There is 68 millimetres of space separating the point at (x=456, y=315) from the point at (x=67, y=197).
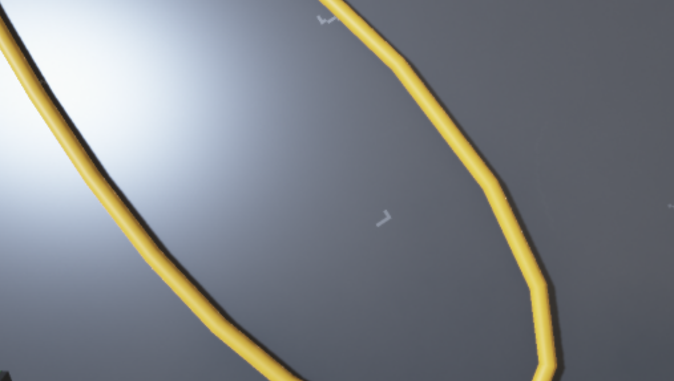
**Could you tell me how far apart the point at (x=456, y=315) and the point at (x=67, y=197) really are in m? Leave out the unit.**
0.068

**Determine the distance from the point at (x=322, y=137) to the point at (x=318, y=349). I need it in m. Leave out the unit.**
0.034

